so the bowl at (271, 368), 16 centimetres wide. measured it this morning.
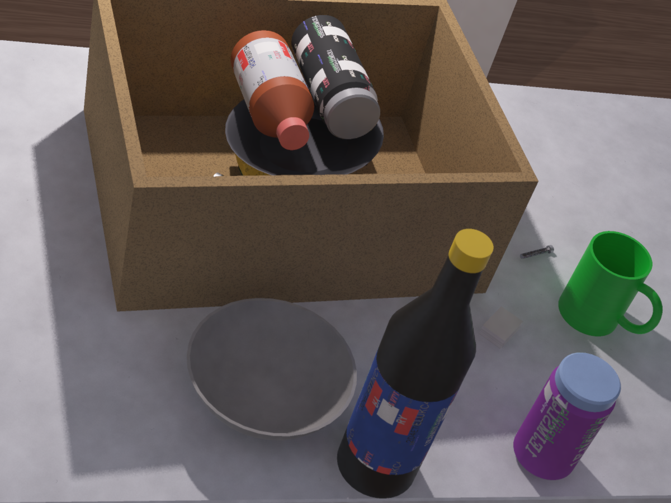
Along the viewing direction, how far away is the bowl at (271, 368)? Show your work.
Real size ≈ 16.0 cm, as given
Edges: (188, 369), (355, 369)
Size in pixels = 355 − 188 = 167 px
Focal length ≈ 1170 px
Distance = focal length × real size / size in pixels = 1170 × 16.0 / 167 = 112.1 cm
